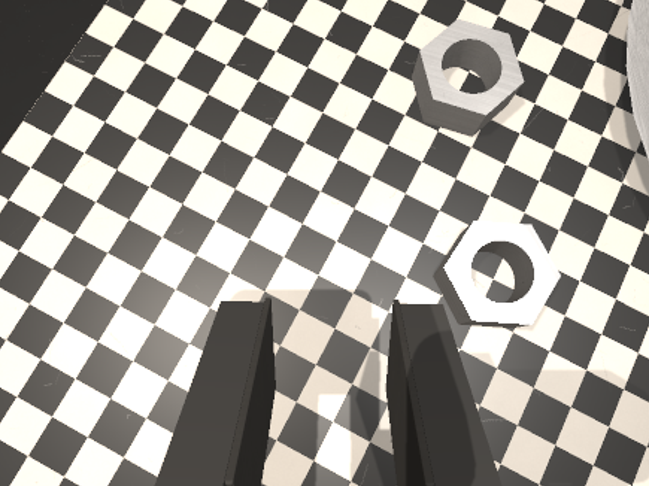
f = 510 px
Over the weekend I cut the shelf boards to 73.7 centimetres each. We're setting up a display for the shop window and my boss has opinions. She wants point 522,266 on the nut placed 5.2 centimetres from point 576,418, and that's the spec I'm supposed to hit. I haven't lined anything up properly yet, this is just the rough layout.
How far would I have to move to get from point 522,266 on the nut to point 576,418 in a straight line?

Straight line: 6.4 centimetres.

